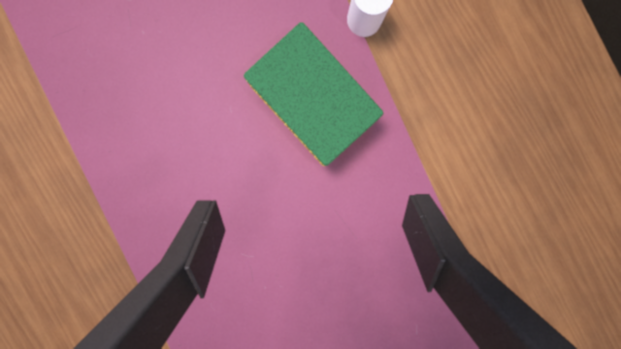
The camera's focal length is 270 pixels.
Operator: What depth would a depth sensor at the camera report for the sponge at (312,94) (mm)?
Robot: ~209 mm
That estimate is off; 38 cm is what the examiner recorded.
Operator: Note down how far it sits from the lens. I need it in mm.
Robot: 380 mm
